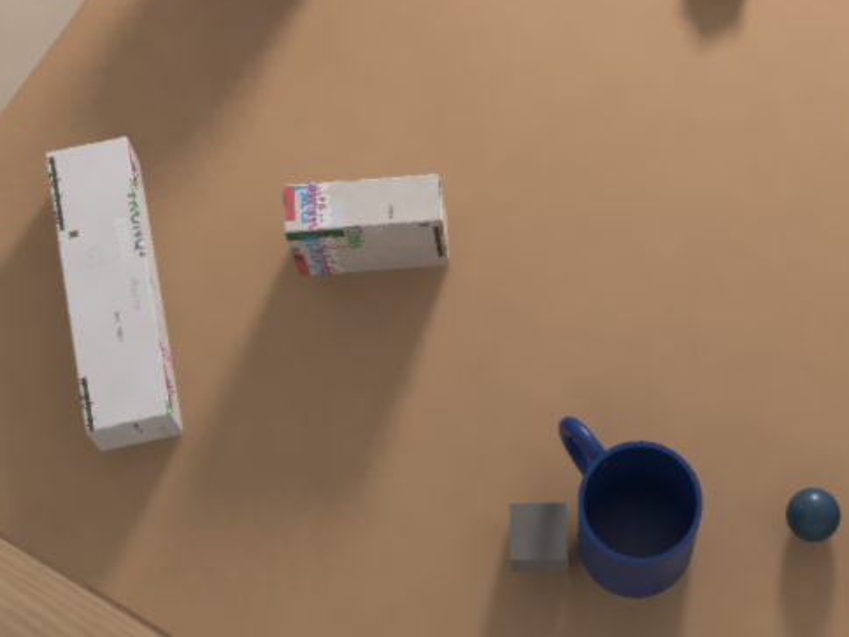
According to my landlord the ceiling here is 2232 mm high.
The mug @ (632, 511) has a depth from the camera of 1212 mm.
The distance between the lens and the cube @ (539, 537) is 1178 mm.
